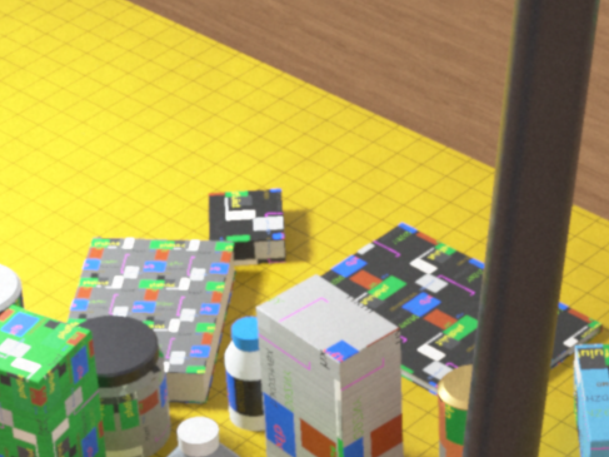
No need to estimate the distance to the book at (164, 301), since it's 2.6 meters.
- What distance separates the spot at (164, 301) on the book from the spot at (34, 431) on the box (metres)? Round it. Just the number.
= 0.4
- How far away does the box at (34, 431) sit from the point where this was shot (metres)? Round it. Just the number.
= 2.2
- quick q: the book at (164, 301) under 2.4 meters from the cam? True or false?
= False.
